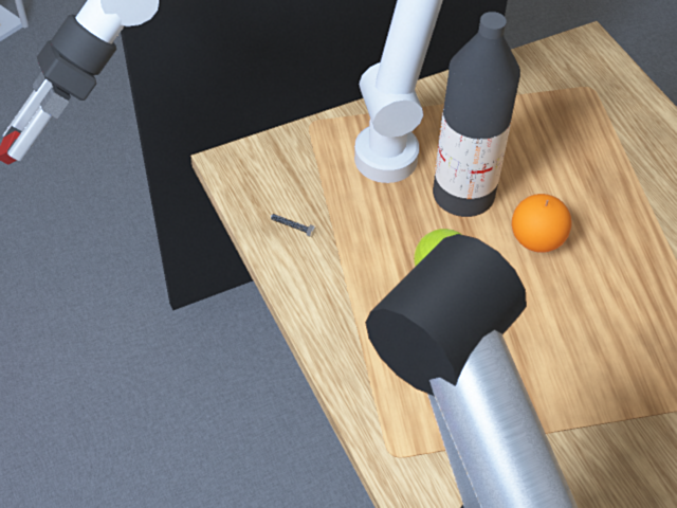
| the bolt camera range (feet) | 4.9 |
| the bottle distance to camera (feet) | 4.5 |
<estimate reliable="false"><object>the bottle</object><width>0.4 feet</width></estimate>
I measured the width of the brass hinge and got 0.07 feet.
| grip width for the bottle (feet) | 0.3 |
